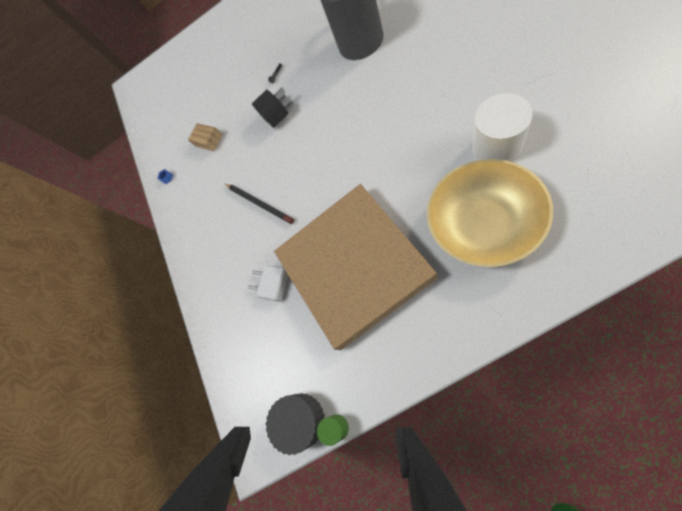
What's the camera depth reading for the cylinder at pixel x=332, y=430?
0.333 m.
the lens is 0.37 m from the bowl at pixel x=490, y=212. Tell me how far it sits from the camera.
0.37 m.
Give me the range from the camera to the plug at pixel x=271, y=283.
0.413 m.
